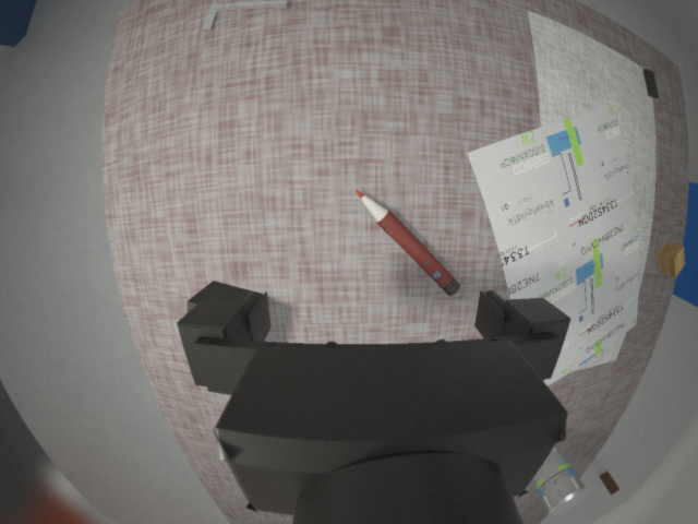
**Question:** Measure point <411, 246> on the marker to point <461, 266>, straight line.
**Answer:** Around 57 millimetres.

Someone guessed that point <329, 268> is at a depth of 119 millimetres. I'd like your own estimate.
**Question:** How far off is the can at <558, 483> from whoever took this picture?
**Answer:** Approximately 201 millimetres.

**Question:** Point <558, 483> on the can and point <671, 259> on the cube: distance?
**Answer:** About 315 millimetres, straight-line.

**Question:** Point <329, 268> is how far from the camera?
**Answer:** Around 247 millimetres.

